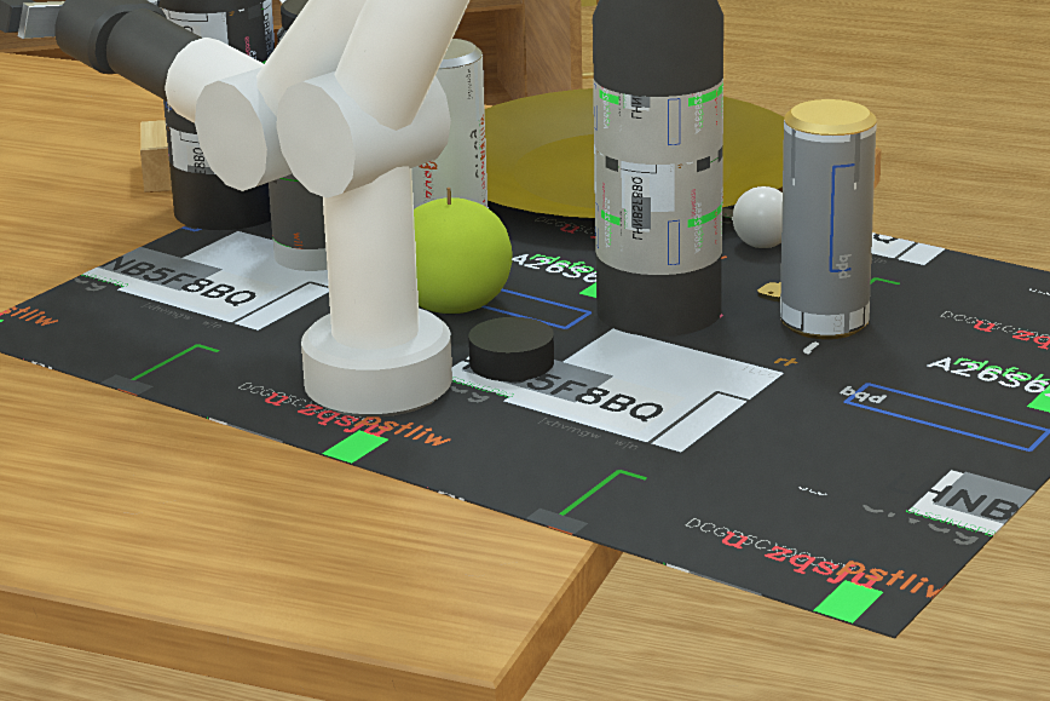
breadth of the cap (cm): 5
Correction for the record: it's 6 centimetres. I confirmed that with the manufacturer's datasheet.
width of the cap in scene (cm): 6
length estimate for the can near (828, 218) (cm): 18
